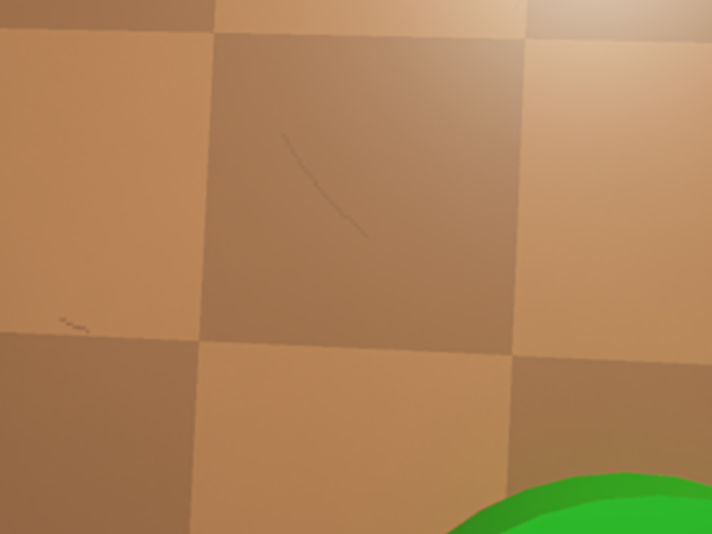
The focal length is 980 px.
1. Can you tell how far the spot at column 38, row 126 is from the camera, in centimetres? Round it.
17
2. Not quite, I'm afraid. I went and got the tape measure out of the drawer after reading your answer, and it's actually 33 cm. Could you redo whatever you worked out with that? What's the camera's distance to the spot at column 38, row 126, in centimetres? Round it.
33
